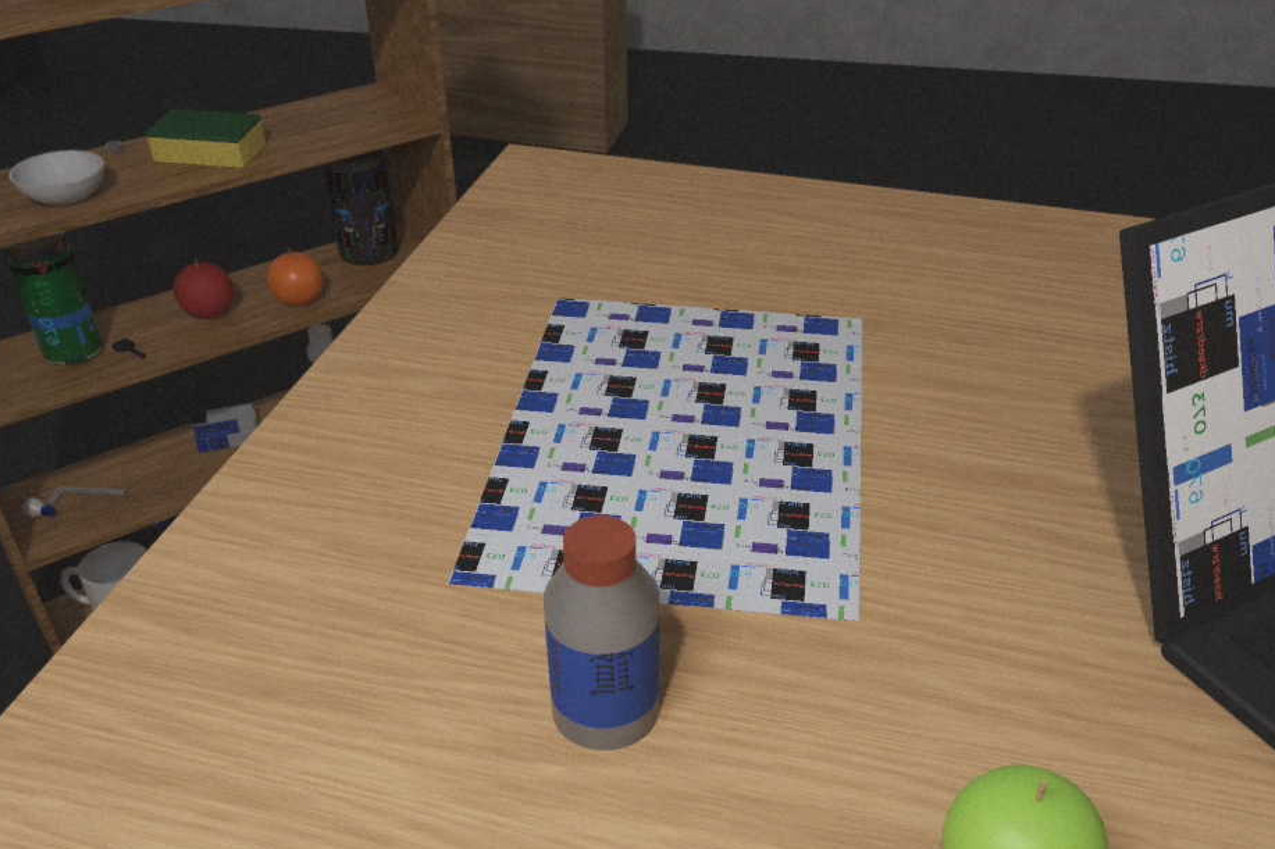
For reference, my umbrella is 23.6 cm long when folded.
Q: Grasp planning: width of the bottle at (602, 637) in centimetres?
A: 4.8 cm
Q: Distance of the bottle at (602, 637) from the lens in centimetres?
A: 51.1 cm
